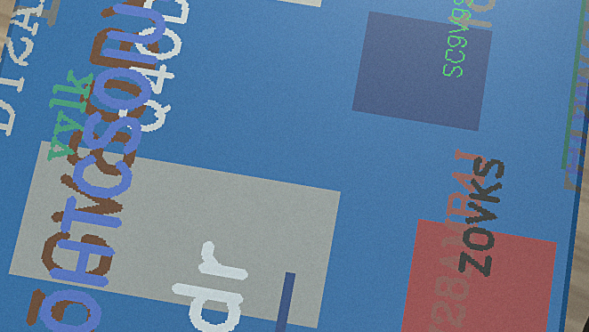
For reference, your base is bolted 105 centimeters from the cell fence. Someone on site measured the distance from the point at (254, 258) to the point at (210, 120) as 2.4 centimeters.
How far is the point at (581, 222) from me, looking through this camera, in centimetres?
~36.5 centimeters.
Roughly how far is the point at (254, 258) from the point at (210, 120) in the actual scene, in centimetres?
2.4 centimeters.
